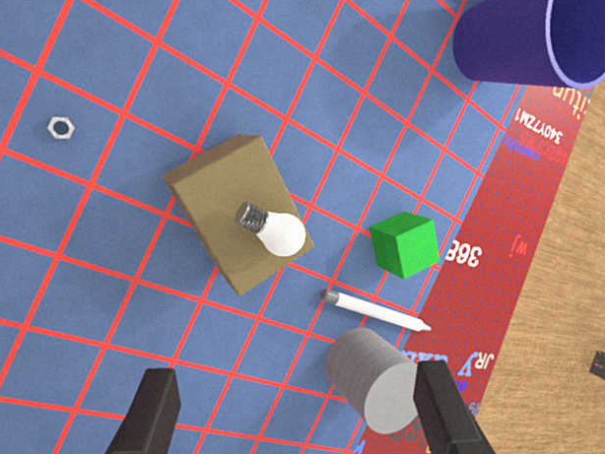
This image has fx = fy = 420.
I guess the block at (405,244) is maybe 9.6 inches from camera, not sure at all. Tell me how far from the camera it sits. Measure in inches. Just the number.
10.6
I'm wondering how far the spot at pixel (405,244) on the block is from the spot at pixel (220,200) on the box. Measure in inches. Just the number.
5
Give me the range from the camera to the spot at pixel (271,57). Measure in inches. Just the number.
9.4
